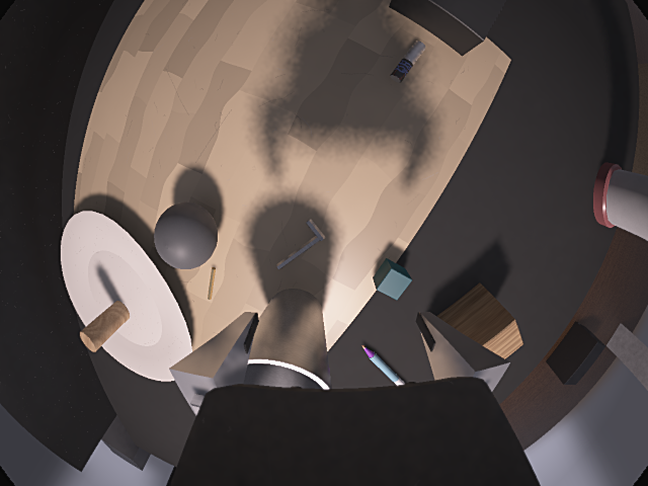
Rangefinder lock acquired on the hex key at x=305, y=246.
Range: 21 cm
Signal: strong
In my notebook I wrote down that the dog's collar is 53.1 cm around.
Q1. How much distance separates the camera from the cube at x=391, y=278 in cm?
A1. 19.8 cm

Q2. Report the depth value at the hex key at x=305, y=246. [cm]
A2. 21 cm

